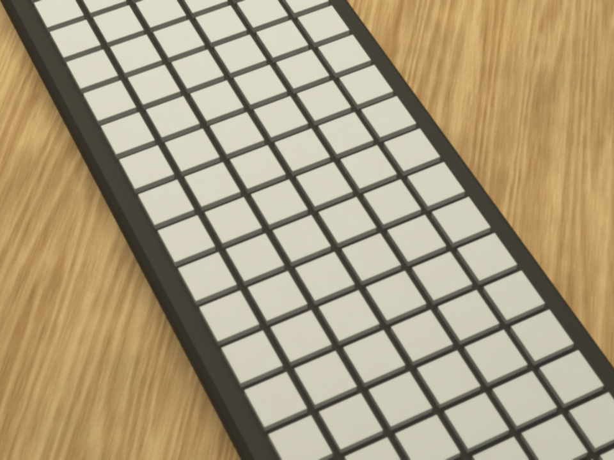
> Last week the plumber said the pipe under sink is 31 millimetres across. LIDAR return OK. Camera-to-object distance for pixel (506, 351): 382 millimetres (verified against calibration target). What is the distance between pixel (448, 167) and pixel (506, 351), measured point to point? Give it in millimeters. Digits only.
67
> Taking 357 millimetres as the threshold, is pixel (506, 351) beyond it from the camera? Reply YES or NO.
YES
